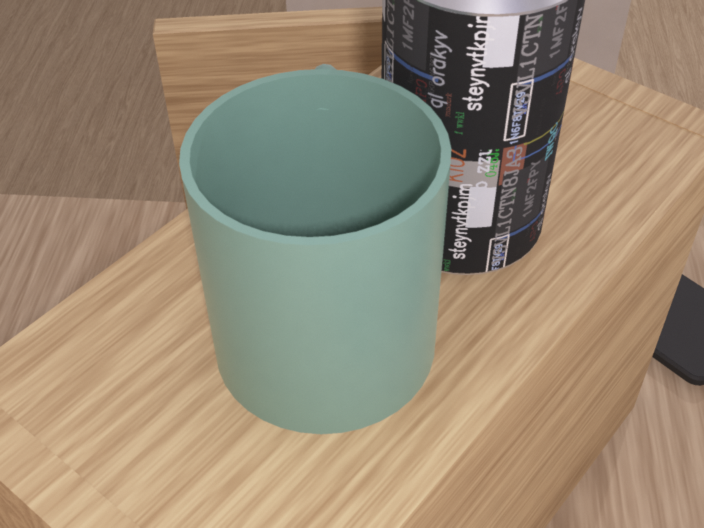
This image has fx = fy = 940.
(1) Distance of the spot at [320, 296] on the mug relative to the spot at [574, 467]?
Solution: 11.4 inches
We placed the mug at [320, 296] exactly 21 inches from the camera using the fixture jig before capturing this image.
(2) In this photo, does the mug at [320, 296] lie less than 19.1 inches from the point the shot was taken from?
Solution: Nope
